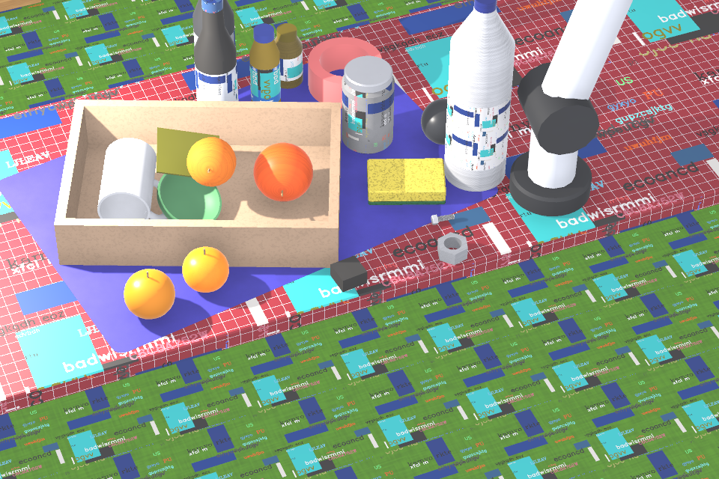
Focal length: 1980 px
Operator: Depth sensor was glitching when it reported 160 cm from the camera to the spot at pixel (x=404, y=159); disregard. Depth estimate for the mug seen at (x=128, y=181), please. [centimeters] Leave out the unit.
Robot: 268
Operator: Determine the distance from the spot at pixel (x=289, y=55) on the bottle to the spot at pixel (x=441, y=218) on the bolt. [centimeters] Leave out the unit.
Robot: 37
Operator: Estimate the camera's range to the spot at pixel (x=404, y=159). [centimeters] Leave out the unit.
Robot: 281
